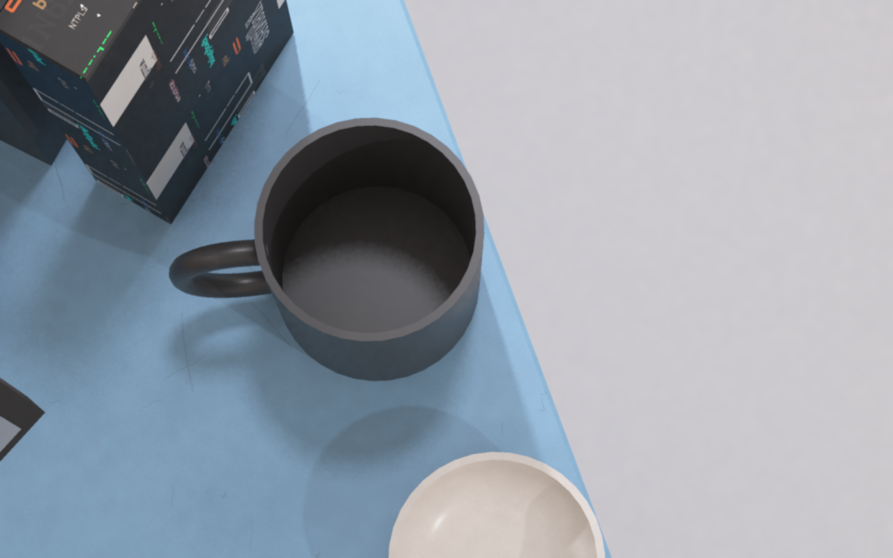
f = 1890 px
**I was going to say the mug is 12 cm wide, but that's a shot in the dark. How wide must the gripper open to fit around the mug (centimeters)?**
10

